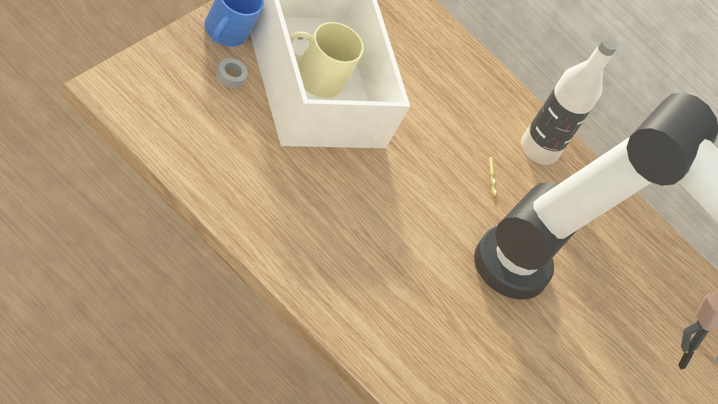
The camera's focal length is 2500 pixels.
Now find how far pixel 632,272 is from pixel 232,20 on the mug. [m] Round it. ~0.8 meters
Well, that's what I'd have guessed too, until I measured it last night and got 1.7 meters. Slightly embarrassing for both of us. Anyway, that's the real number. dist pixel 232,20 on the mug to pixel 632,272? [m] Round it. 1.7 meters
